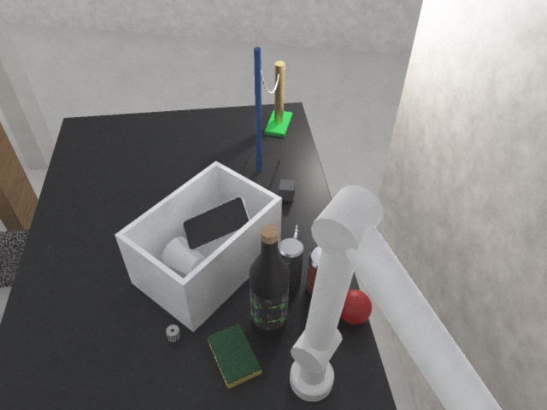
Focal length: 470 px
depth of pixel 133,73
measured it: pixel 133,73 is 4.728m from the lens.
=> 4.728m
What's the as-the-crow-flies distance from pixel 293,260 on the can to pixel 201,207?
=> 0.4m
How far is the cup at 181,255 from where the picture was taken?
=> 1.439m
